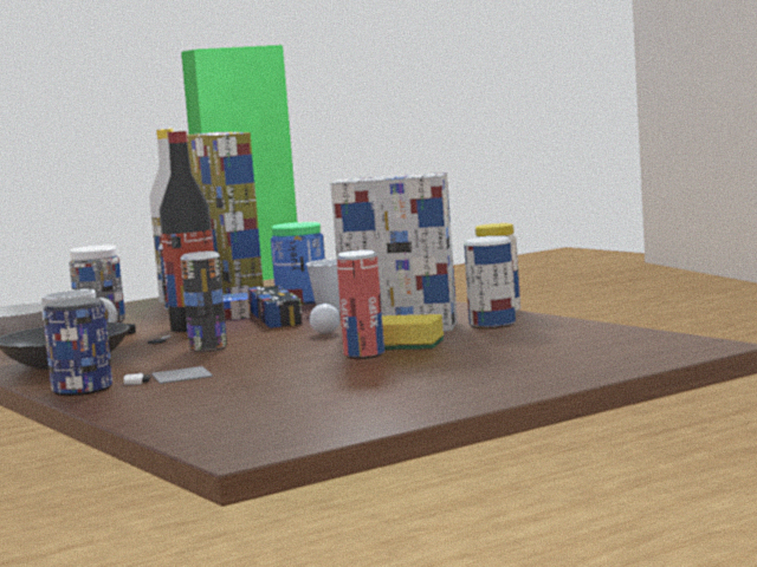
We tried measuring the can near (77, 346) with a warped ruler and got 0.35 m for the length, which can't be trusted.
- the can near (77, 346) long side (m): 0.12
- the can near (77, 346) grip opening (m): 0.07
